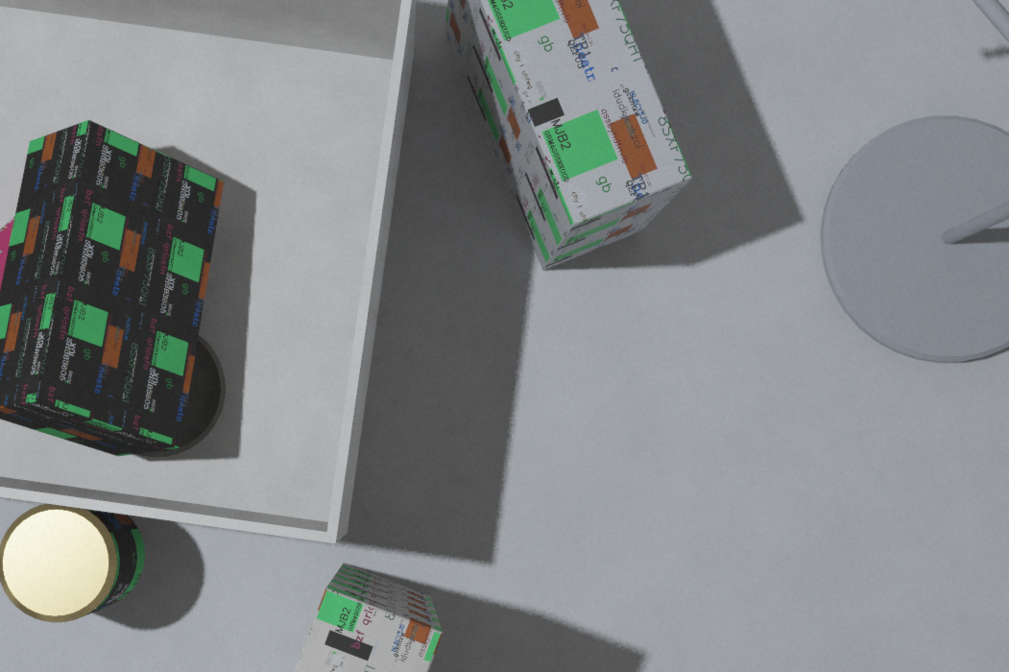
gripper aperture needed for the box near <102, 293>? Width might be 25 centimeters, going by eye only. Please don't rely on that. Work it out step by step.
Depth ≈ 105.3 cm
Edges: (5, 268), (202, 307)
Size in the image = √((202 - 5)² + (307 - 268)²) = 201 px
Focal length ≈ 1840 px
Actual size = depth · size in the image / focal length = 105.3 · 201 / 1840 = 11.5 cm
